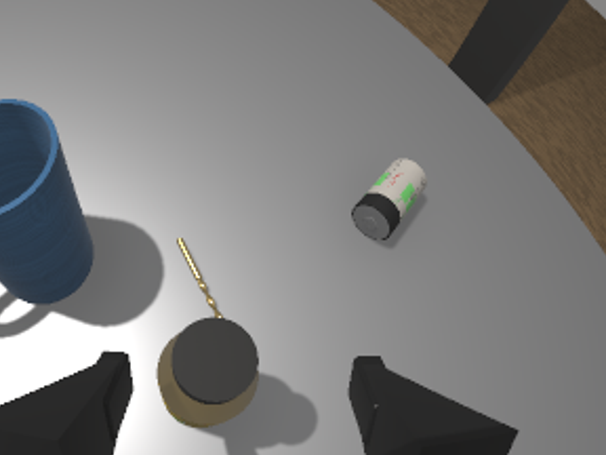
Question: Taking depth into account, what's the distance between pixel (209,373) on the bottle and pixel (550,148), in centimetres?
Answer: Roughly 179.1 cm.

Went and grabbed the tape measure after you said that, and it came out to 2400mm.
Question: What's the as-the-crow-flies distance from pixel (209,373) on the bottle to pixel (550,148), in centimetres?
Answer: 240 cm.

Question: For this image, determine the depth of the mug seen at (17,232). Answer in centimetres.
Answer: Roughly 21.1 cm.

